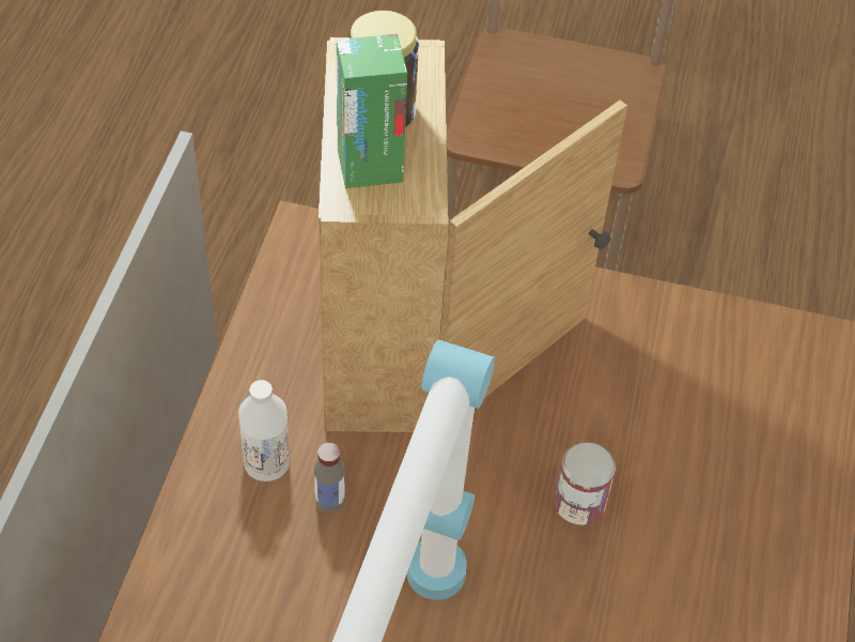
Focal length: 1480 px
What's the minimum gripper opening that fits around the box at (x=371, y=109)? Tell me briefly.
Roughly 0.3ft.
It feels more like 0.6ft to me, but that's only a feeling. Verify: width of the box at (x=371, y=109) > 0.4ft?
no
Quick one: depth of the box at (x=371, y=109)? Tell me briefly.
Close to 5.7ft.
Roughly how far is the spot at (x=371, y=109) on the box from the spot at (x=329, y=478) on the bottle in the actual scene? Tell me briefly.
About 1.8ft apart.
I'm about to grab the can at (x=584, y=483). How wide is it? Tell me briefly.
Around 0.2ft, I'd say.
